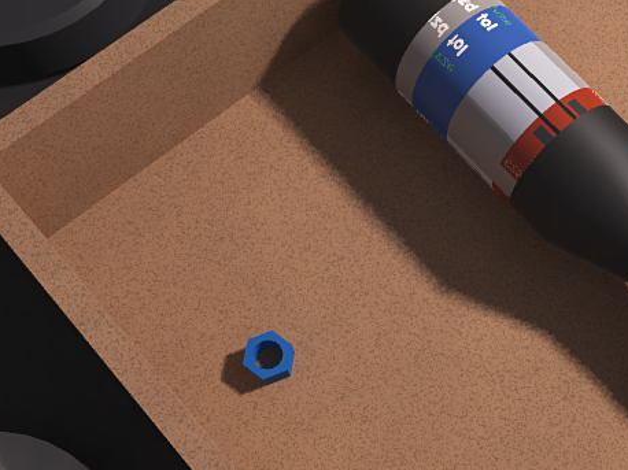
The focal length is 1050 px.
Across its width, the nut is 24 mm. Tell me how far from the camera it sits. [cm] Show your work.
True size ~ 2.4 cm (given)
Opposite edges: (245, 367), (292, 348)
Apparent size = sqrt((292 - 245)**2 + (367 - 348)**2) = 51 px
Distance = focal length * true size / apparent size = 1050 * 2.4 / 51 = 49.4 cm
